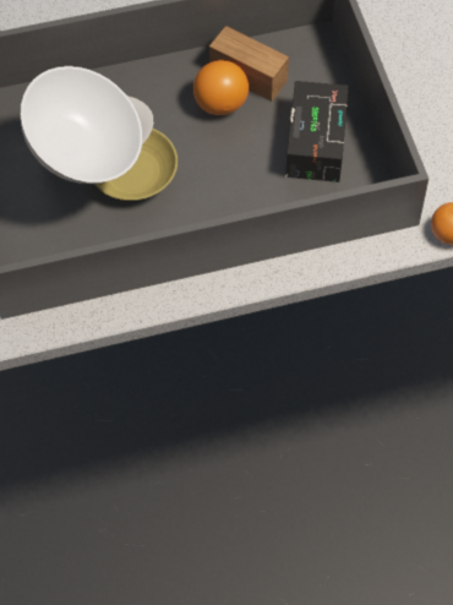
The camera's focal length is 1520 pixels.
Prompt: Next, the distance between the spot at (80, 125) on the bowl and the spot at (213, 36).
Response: Around 0.3 metres.

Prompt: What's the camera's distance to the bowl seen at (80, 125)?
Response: Around 2.12 metres.

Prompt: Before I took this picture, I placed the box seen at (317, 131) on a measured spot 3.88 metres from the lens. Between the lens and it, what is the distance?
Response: 3.88 metres.

